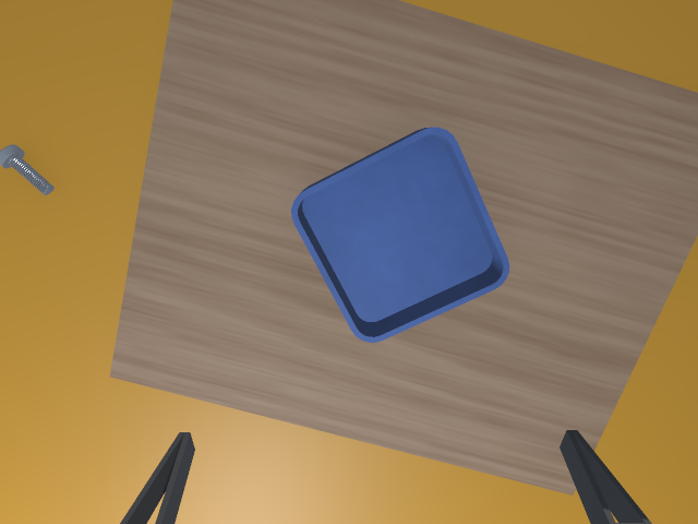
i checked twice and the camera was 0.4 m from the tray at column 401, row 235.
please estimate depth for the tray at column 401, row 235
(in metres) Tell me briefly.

Using the given value, 0.4 m.

